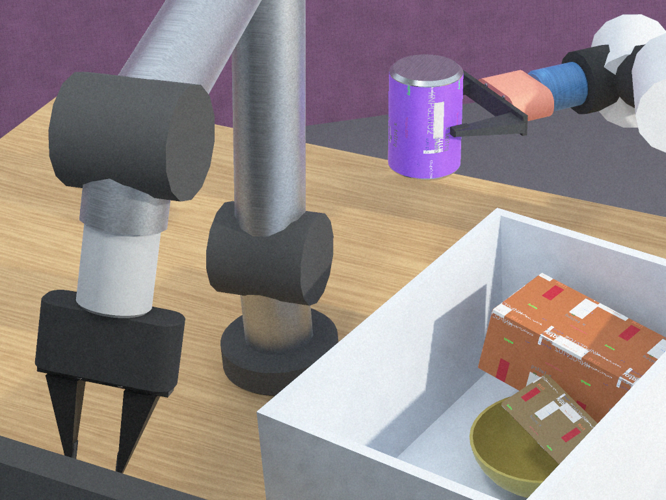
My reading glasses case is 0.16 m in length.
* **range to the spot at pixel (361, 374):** 1.65 m
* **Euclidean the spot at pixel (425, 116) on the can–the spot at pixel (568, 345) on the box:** 0.3 m
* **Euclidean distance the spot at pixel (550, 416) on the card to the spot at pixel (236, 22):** 0.45 m
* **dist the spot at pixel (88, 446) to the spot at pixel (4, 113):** 2.37 m
